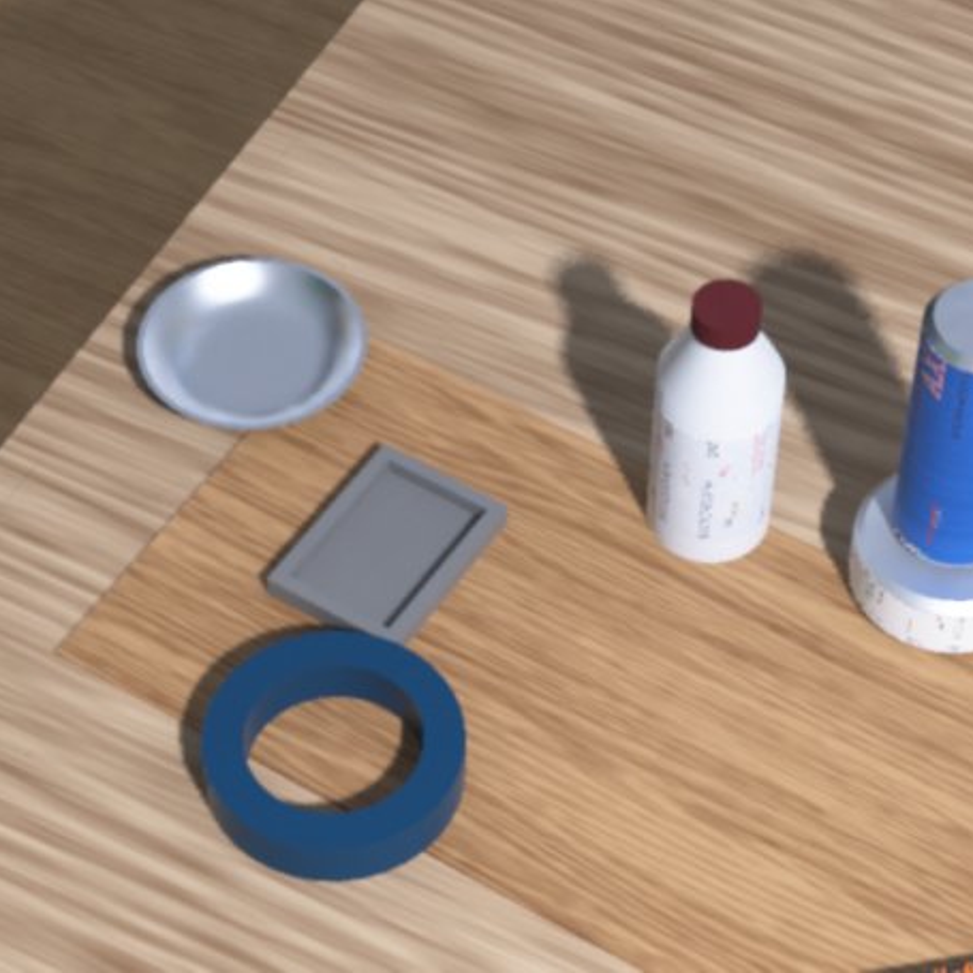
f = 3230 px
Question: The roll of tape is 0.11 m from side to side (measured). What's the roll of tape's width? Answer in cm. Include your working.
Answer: Real size = 11.0 cm (as stated)
So the width is 11.0 cm.
